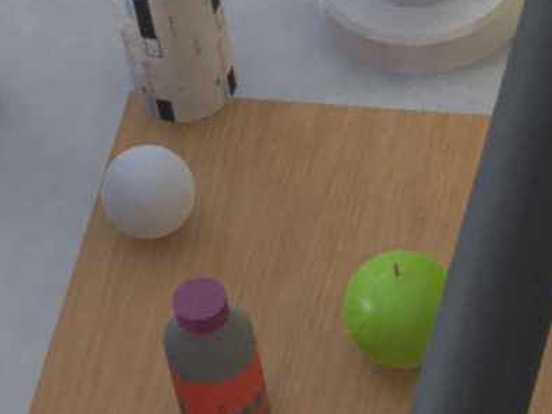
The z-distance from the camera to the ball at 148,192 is 1.7 metres.
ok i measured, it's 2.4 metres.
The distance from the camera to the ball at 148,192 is 2.4 metres.
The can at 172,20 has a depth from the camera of 2.4 metres.
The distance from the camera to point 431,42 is 2.5 metres.
